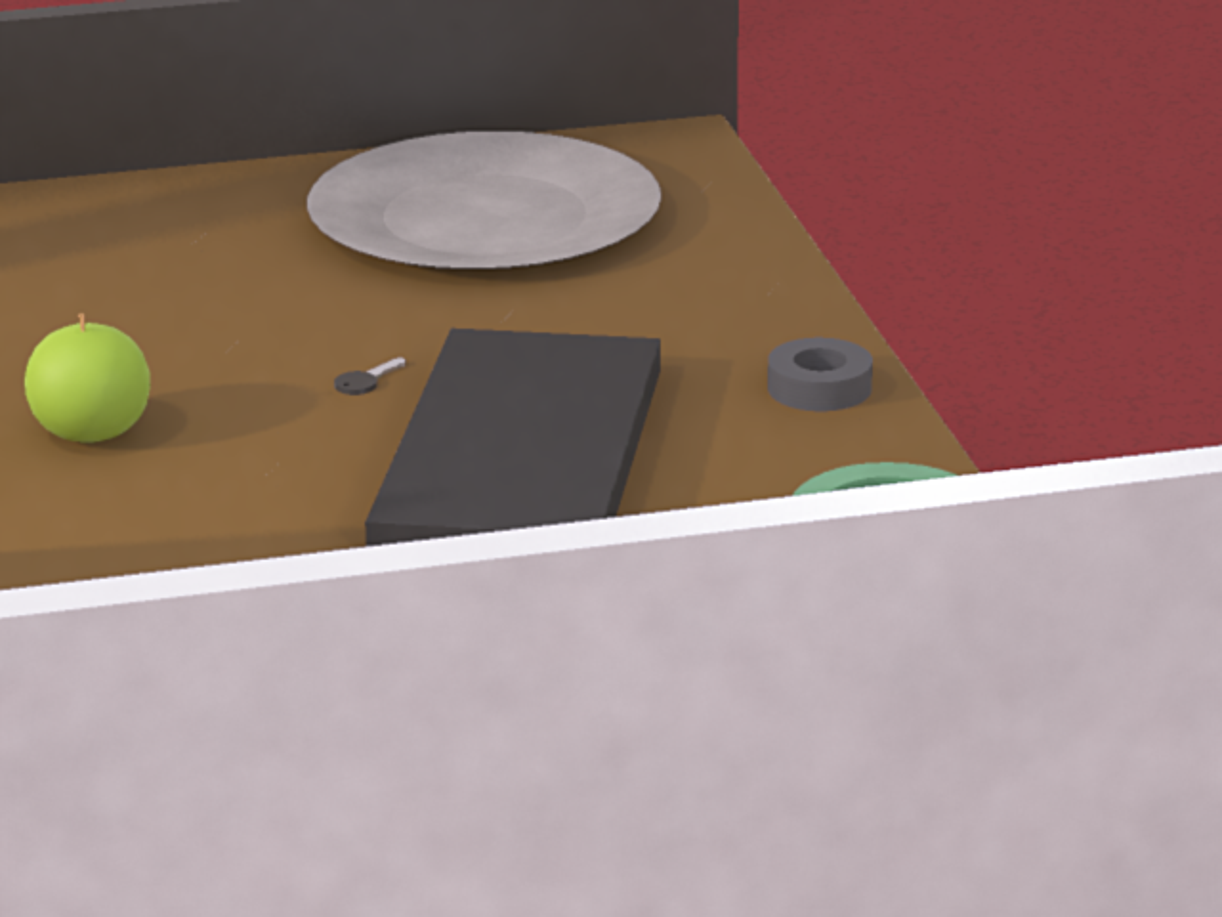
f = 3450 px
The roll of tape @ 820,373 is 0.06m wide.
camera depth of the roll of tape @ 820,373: 2.01m
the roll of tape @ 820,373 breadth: 0.06m
